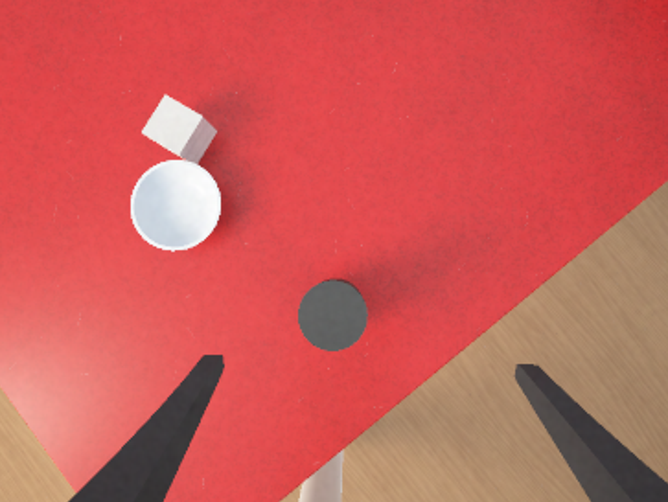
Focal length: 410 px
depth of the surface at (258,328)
373 millimetres
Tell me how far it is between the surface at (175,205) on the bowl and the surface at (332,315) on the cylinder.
188 millimetres
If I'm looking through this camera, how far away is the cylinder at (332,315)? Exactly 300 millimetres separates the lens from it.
300 millimetres
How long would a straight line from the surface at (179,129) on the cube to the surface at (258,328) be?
189 millimetres
